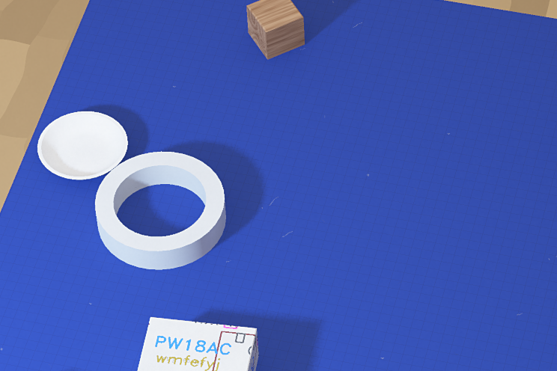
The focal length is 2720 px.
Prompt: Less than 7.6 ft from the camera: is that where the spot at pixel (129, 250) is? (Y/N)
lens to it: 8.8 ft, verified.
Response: N.

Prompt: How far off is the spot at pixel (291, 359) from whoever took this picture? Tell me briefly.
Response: The camera is 8.6 ft from the spot at pixel (291, 359).

